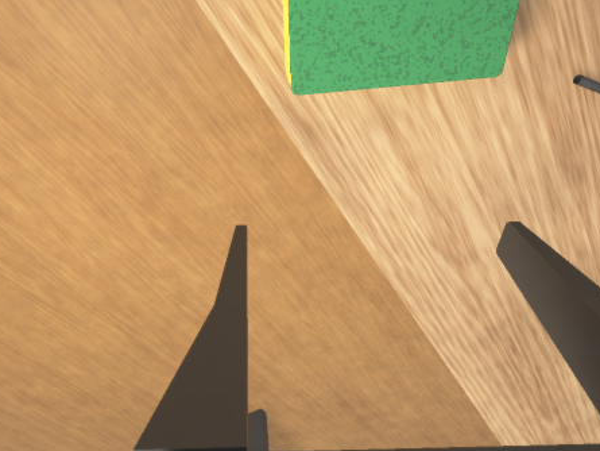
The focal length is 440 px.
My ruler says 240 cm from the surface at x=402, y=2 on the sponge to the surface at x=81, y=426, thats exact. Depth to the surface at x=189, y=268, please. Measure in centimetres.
157 cm from the camera.
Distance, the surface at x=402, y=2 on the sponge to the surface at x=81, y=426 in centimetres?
It's 240 cm.
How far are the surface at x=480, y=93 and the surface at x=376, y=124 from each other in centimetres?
It comes to 8.3 cm.
